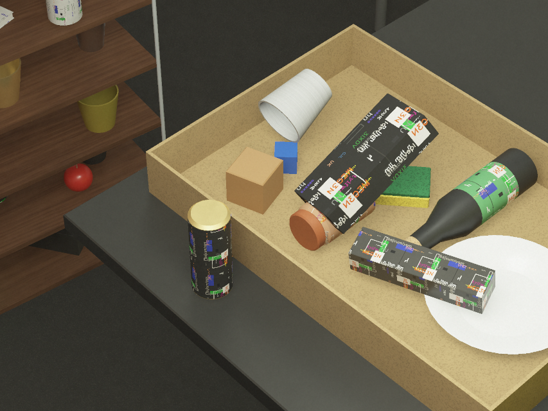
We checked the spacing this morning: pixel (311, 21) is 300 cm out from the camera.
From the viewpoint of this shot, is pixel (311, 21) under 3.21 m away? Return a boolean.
True
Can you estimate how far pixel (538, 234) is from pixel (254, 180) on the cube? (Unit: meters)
0.31
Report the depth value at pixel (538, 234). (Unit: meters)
1.57
